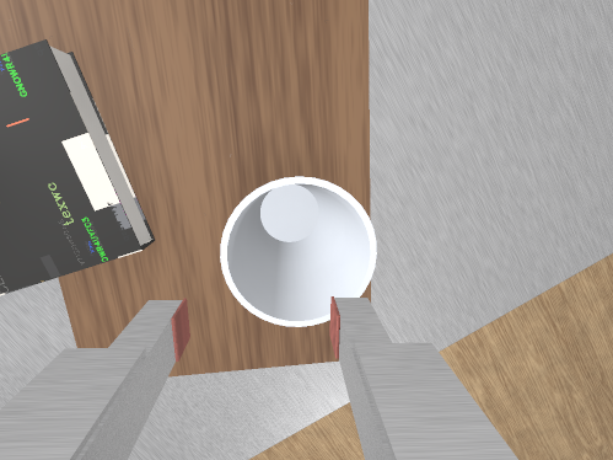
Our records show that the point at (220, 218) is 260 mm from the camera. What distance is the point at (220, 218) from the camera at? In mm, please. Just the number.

260

